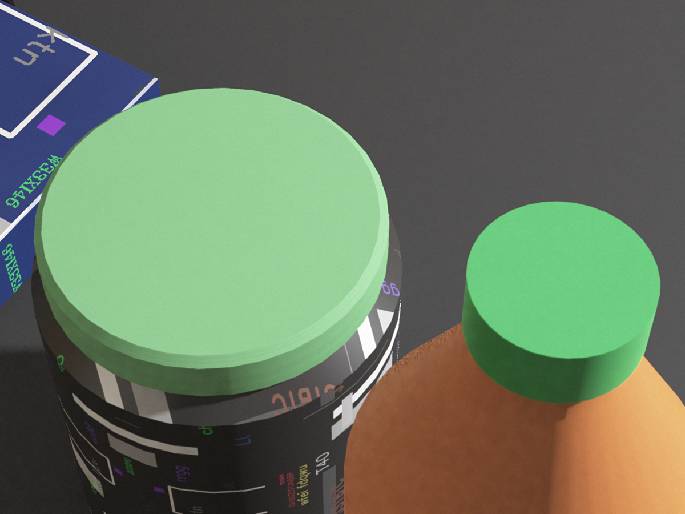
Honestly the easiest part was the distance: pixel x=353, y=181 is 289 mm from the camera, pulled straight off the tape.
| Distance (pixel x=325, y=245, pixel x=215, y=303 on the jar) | 22 mm |
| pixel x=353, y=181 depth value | 289 mm |
